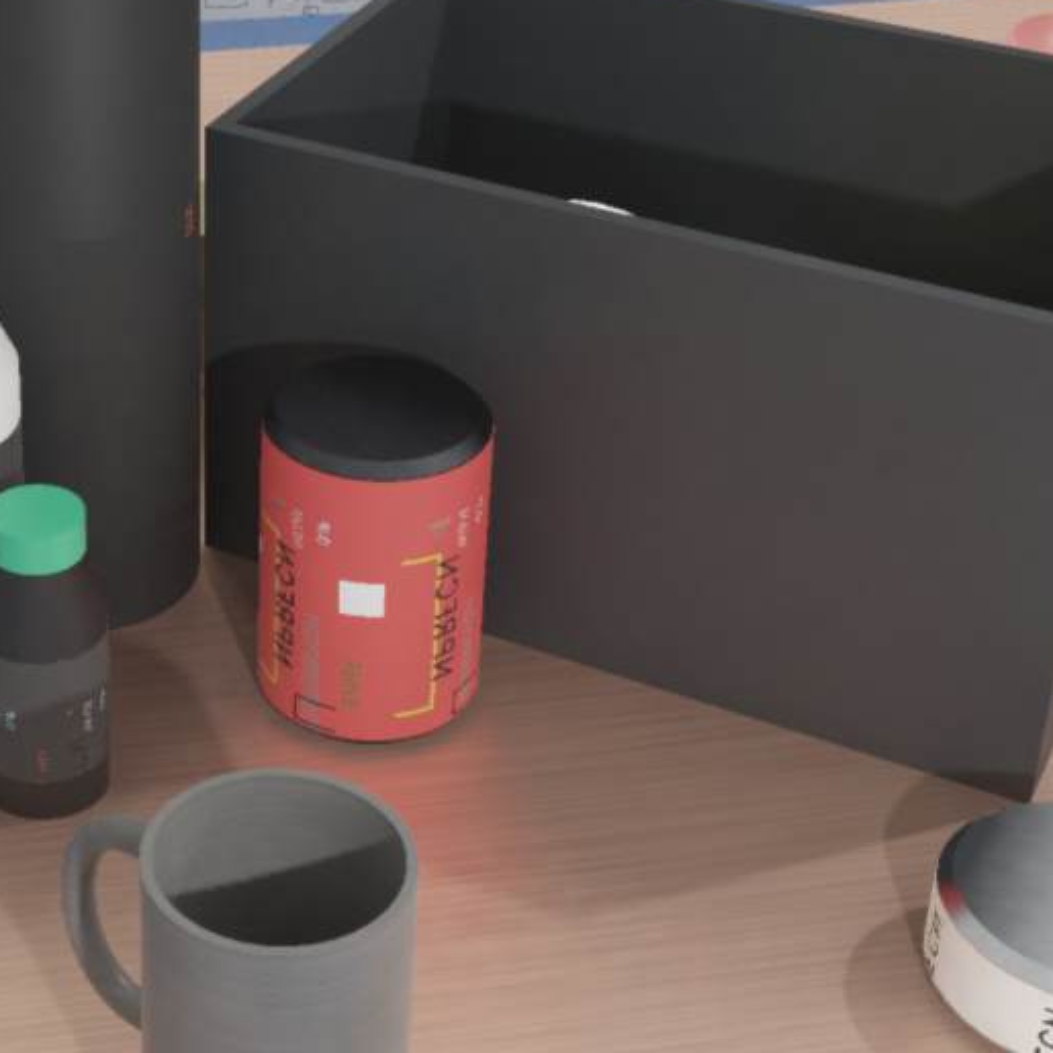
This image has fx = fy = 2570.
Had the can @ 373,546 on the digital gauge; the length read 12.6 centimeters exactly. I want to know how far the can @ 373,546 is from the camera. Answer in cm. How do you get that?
Physical size = 12.6 cm, as given
Edges: (369, 743), (379, 357)
Apparent size = √((379 − 369)² + (743 − 357)²) = 386 px
Depth = focal length × physical size ÷ apparent size = 2570 × 12.6 ÷ 386 = 83.9 cm
